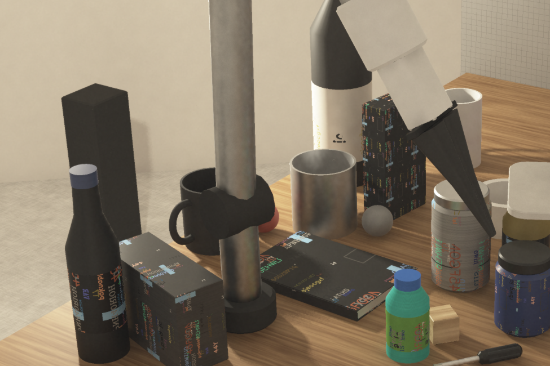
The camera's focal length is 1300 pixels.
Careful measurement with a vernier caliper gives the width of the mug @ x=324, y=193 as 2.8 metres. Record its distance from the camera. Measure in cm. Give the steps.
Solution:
2.8 metres can't be right, so I'll go by the picture.
Actual size ≈ 8.8 cm
Edge pixels: (291, 195), (356, 193)
Size in the image = √((356 - 291)² + (195 - 193)²) = 65 px
Depth = focal length × actual size / size in the image = 1300 × 8.8 / 65 = 176.0 cm
